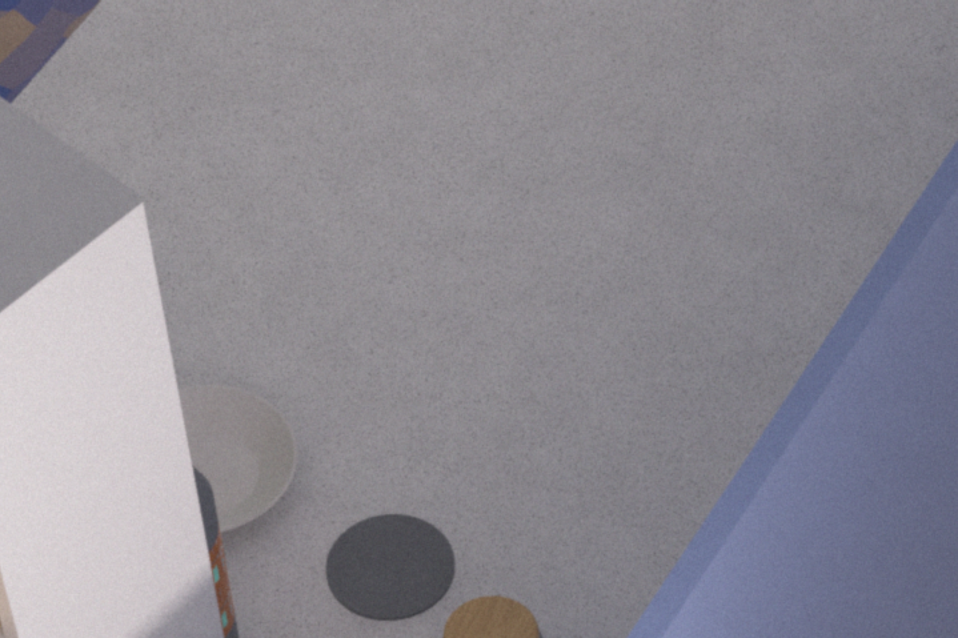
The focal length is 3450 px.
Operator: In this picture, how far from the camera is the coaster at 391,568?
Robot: Seen from the camera, the coaster at 391,568 lies at a depth of 2.74 meters.
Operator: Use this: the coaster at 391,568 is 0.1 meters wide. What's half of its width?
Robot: That comes to 0.05 meters.
